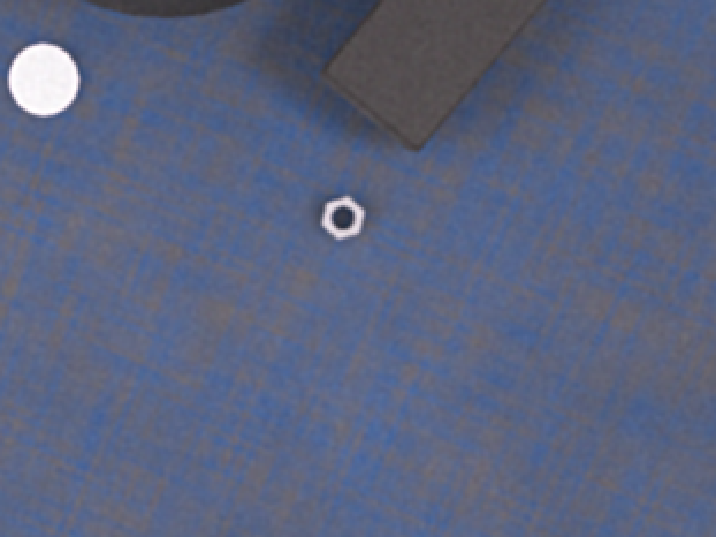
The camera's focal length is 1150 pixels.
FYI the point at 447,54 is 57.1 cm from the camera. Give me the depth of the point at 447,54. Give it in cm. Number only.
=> 57.1
